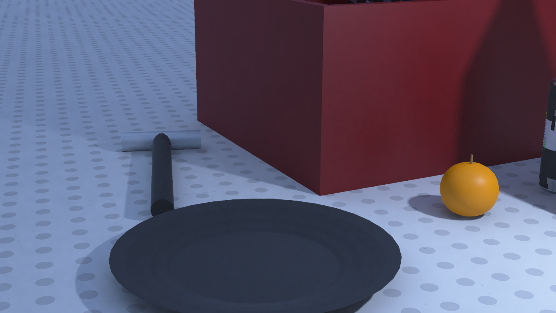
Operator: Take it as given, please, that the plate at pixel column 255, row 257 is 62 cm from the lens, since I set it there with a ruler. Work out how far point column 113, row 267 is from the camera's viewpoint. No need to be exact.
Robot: 57 cm.
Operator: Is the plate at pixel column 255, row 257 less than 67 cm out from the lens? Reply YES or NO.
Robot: YES.
